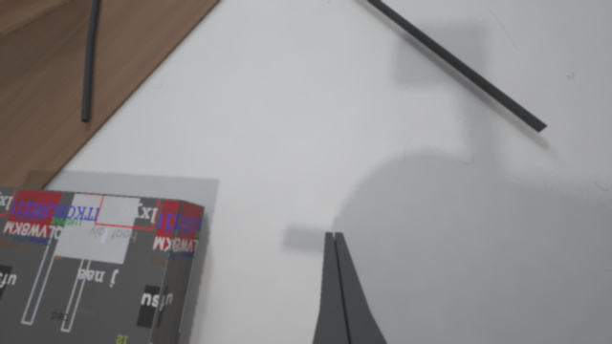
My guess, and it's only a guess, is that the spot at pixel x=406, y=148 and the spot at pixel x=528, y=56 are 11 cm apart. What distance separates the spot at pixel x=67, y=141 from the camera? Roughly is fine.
about 17 cm
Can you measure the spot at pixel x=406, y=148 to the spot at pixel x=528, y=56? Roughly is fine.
about 8 cm
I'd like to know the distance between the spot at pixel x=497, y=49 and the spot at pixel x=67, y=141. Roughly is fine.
about 25 cm
